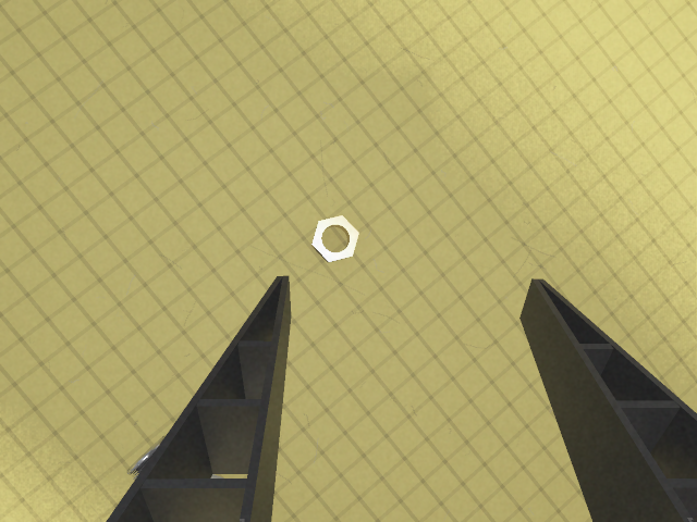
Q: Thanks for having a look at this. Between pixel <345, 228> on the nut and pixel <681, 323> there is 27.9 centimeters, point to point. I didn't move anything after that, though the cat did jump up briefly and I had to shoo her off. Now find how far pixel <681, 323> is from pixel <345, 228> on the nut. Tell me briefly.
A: From pixel <345, 228> on the nut to pixel <681, 323> it is 27.9 centimeters.
